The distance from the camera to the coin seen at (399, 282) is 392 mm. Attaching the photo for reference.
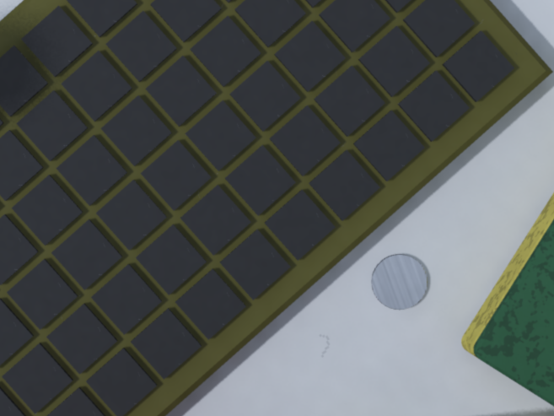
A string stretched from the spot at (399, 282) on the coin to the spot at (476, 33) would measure 63 mm.
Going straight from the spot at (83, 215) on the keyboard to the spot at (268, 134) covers 48 mm.
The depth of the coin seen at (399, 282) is 392 mm.
